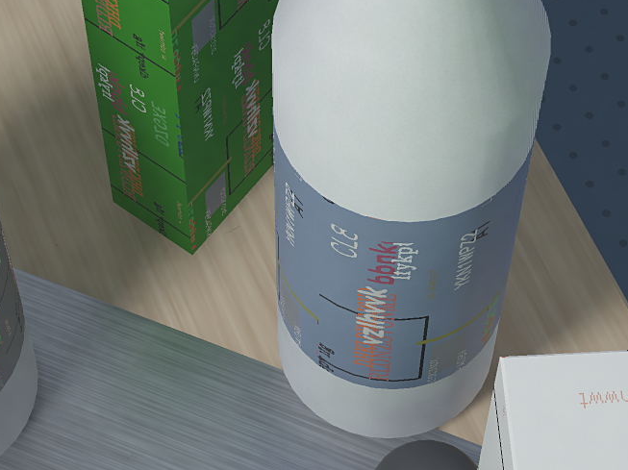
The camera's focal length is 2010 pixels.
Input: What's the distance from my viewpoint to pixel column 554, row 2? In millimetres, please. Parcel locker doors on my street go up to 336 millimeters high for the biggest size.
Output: Roughly 1522 millimeters
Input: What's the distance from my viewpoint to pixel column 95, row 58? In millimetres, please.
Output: Roughly 655 millimeters
